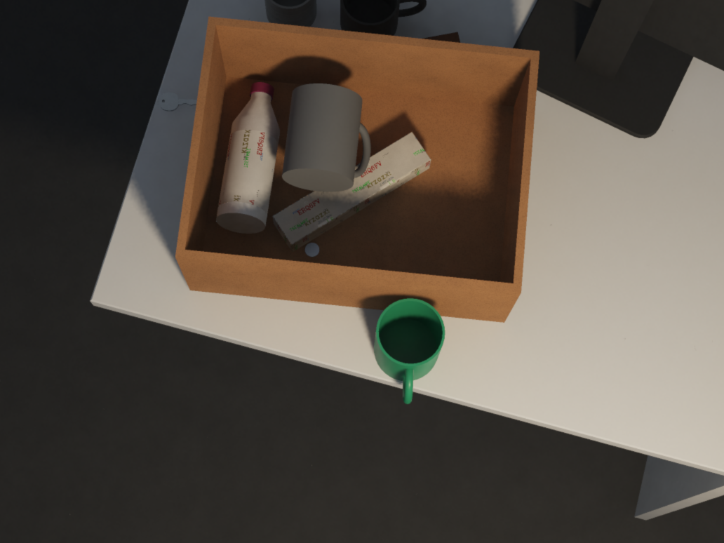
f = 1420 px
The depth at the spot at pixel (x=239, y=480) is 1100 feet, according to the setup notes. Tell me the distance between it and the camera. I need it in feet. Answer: I think there's been a mix-up: it looks like 7.7 feet, not 1100 feet.
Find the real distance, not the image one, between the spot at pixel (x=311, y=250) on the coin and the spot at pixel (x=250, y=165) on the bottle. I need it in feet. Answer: That's roughly 0.4 feet.
